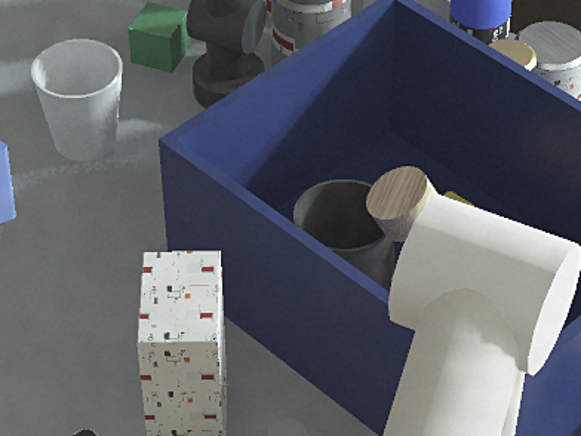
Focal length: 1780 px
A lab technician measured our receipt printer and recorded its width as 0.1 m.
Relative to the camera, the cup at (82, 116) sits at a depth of 1.72 m.
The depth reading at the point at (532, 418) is 1.41 m.
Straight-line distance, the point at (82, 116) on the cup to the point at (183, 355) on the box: 0.41 m.
